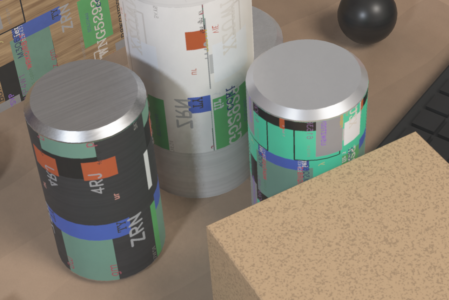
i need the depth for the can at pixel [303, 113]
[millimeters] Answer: Maybe 558 mm.
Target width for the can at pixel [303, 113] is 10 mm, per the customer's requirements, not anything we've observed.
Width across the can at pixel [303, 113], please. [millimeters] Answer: 64 mm or so.
